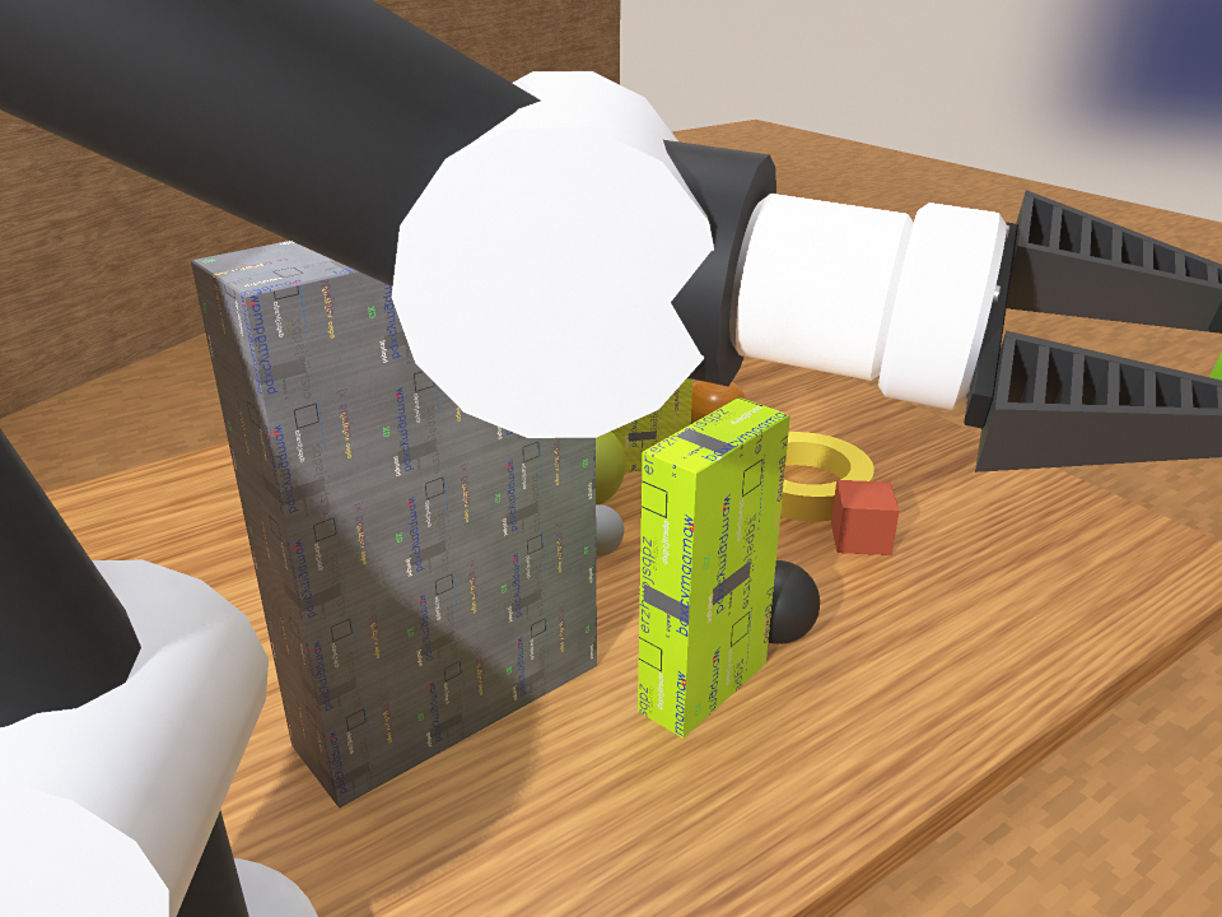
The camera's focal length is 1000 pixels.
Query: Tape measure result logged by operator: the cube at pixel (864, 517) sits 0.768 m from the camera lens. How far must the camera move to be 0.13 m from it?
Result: 0.638 m.
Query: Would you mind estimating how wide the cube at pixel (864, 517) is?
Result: 0.049 m.
